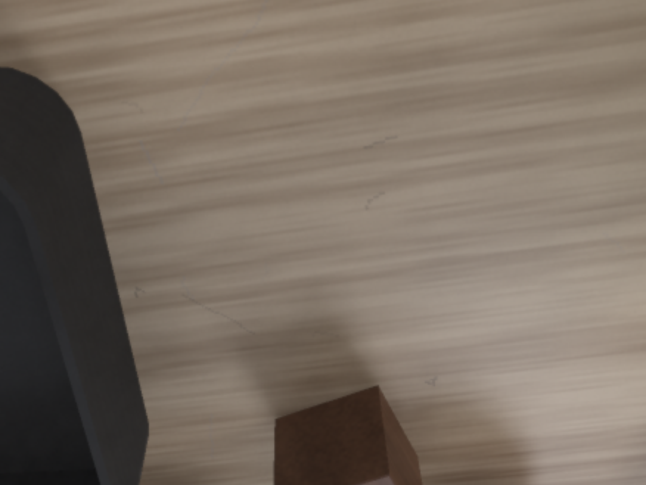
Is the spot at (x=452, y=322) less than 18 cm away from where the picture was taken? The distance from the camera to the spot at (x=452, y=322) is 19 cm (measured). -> No.
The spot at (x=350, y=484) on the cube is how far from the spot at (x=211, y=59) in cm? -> Roughly 10 cm.
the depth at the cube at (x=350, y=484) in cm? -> Roughly 18 cm.
